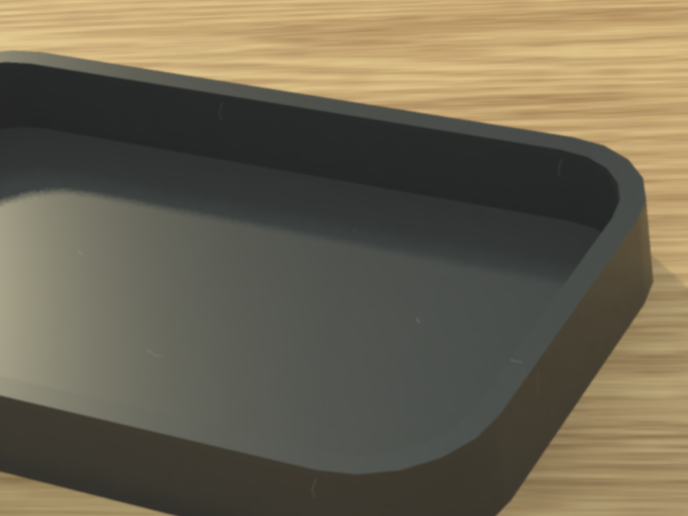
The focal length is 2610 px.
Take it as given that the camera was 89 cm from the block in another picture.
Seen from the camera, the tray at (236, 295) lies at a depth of 67.9 cm.
